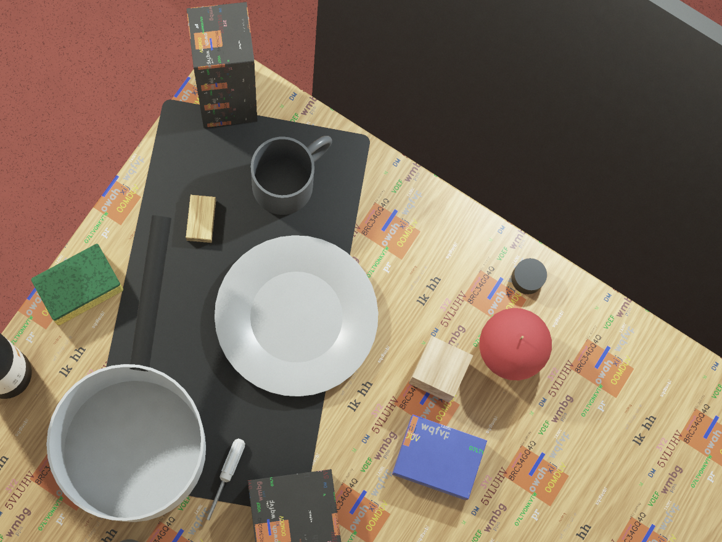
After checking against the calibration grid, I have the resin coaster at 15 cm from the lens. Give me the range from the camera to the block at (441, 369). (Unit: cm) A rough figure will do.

161

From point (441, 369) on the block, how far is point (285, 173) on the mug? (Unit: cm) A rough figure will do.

31

